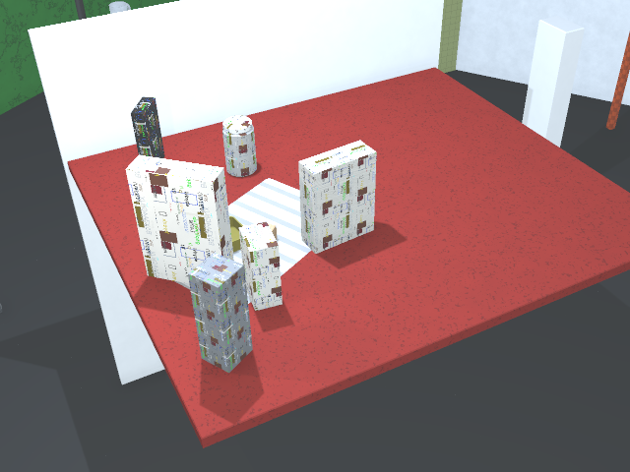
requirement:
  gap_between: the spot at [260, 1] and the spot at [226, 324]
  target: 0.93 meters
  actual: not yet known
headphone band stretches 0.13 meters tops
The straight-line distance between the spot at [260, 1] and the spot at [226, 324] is 1.09 meters.
